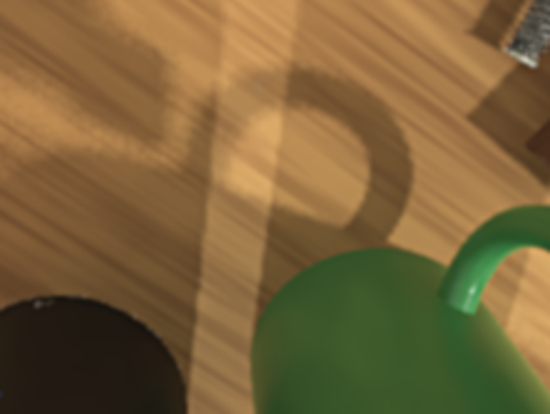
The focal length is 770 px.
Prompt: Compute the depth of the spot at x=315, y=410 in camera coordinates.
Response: Somewhere near 17 cm.

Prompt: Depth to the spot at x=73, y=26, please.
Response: Looks like 19.8 cm.

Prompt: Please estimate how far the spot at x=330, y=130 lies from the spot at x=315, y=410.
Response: Just about 7.9 cm.

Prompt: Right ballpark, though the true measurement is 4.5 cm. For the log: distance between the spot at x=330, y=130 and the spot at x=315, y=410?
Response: 4.5 cm

